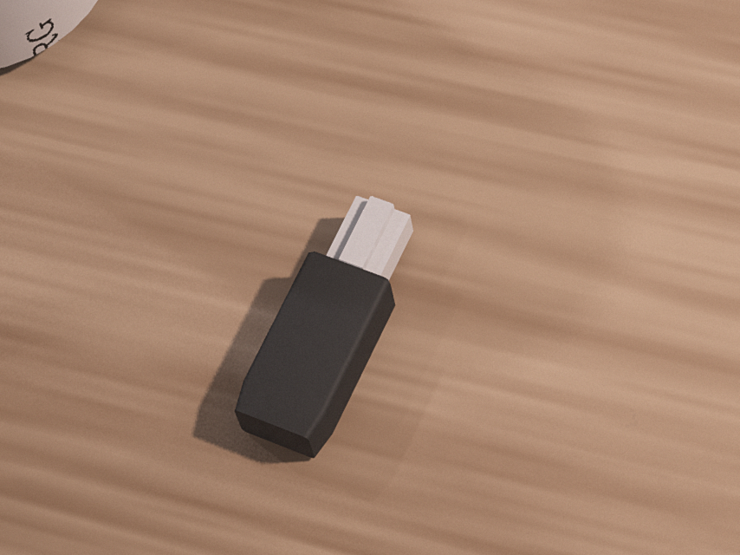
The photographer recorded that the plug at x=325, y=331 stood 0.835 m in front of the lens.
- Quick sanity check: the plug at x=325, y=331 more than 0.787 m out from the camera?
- Yes
